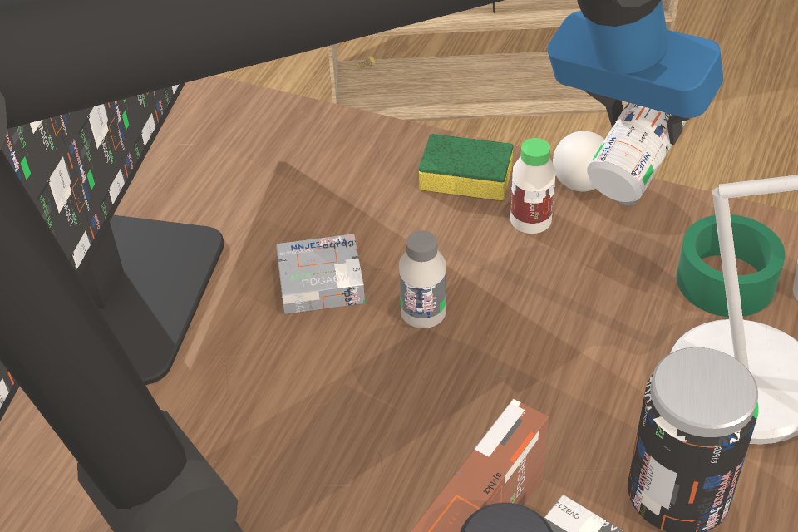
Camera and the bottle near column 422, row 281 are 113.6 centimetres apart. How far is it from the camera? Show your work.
Depth = 113.6 cm (as stated)
Answer: 113.6 cm
